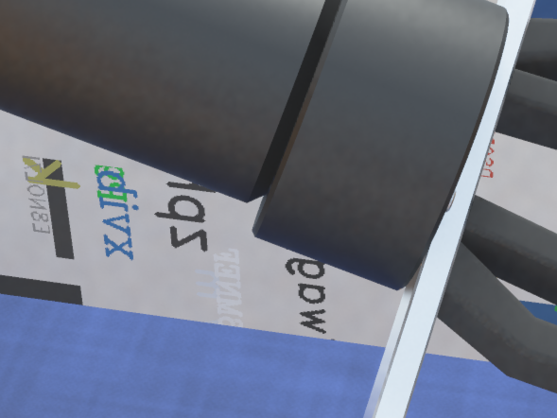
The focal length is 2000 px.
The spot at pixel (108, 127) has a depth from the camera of 0.394 metres.
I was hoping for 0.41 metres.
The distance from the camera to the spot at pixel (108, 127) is 0.394 metres.
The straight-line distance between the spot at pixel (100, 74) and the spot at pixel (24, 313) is 0.234 metres.
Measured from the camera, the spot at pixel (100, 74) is 0.386 metres away.
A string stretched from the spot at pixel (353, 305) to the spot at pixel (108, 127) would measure 0.516 metres.
